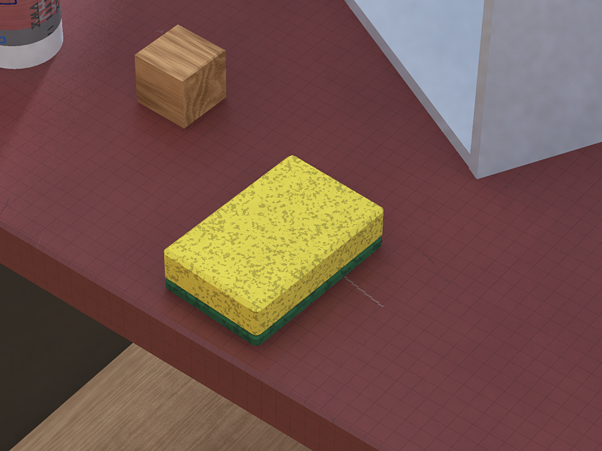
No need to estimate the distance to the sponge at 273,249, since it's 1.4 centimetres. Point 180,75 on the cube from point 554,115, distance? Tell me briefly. 18.3 centimetres
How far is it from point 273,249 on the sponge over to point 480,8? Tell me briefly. Straight line: 22.7 centimetres.
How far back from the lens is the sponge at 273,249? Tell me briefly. Roughly 94.6 centimetres. The 1.4 centimetres figure must have the wrong number or unit.
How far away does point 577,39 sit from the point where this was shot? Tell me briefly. About 98.4 centimetres from the camera.
